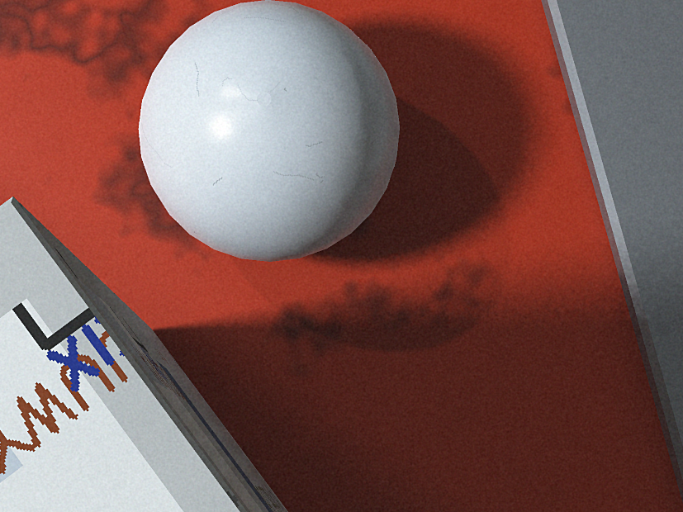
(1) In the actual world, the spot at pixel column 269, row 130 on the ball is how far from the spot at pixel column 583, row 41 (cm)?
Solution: 10.6 centimeters.
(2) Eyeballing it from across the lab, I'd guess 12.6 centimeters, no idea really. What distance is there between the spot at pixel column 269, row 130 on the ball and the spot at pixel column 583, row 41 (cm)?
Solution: 10.6 centimeters.
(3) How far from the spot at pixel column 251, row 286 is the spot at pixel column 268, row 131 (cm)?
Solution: 7.2 centimeters.
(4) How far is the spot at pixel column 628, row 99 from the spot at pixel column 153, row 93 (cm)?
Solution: 13.1 centimeters.
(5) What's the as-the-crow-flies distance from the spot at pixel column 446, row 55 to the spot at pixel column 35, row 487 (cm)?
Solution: 24 centimeters.
